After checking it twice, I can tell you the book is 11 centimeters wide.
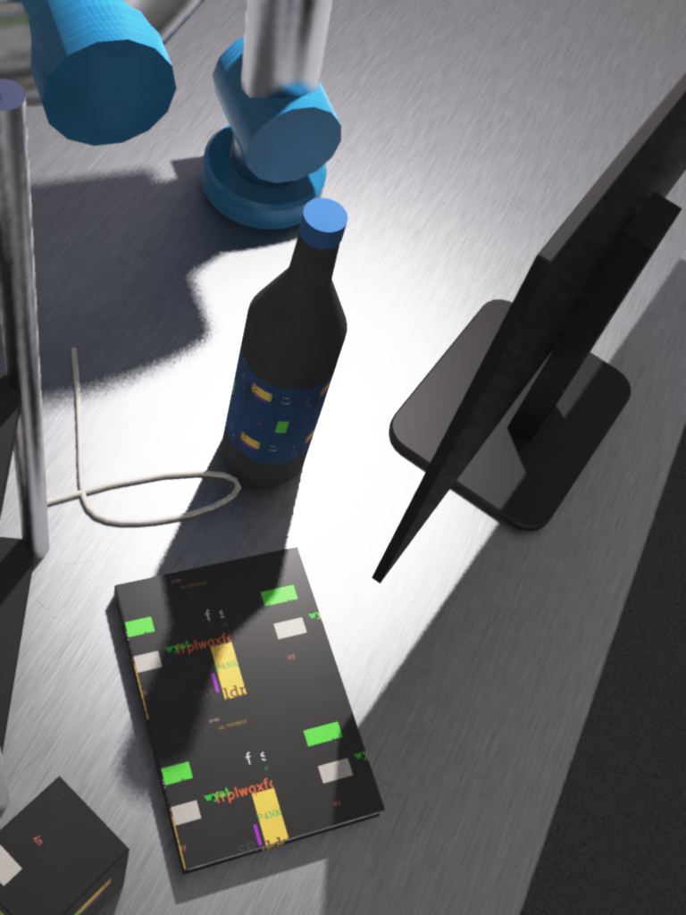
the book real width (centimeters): 11
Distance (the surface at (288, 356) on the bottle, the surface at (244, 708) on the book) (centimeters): 19
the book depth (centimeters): 62
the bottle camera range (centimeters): 59
